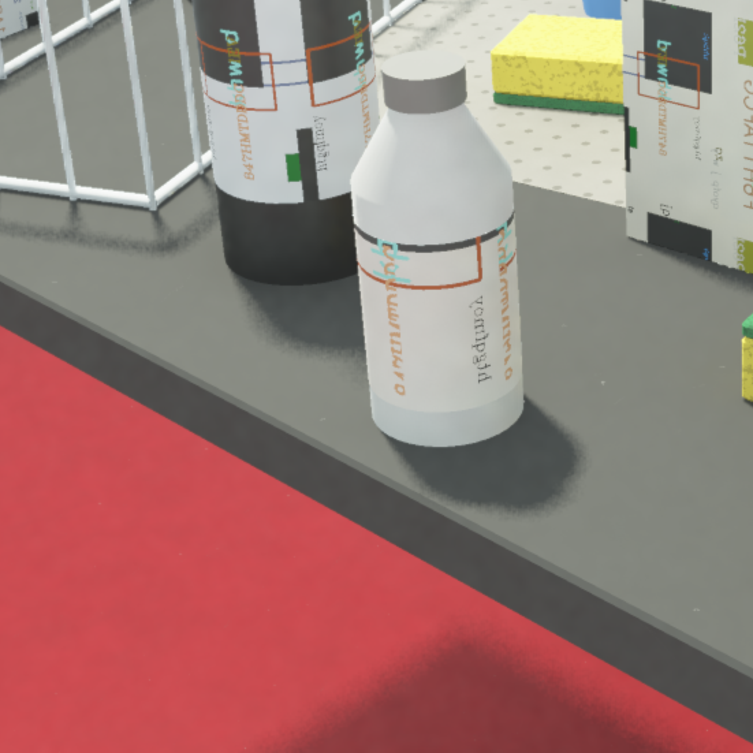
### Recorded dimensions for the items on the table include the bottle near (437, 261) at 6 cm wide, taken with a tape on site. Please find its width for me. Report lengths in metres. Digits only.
0.06

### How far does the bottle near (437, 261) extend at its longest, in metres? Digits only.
0.152

